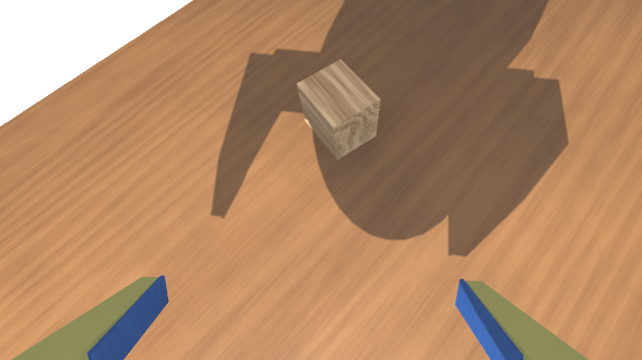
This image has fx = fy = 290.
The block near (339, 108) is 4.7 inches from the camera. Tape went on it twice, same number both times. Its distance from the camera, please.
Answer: 4.7 inches
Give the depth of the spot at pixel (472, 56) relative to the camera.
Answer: 6.3 inches
